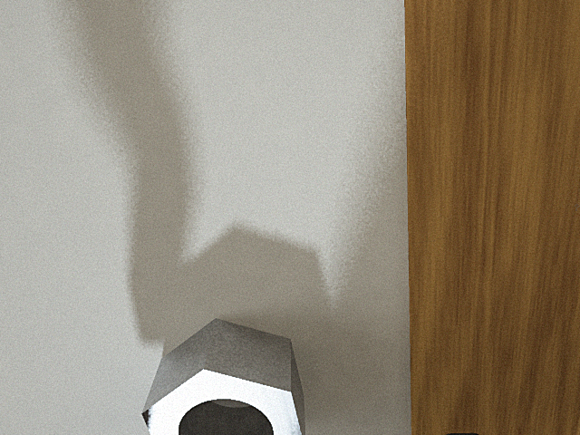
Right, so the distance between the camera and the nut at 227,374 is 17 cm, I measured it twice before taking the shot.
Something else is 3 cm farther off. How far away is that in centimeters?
It works out to 20 cm.
